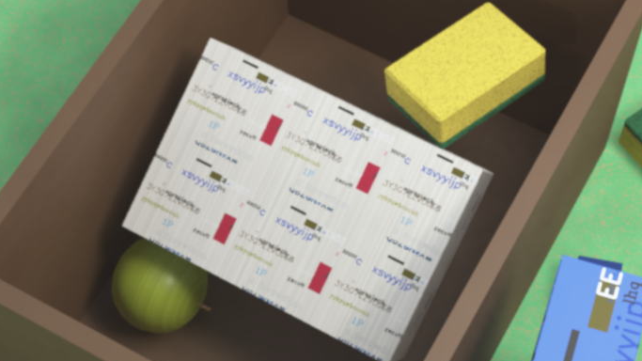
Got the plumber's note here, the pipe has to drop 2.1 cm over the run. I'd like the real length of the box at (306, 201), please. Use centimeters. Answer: Around 21.8 cm.
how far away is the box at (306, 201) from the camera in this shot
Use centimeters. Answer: Around 101.8 cm.
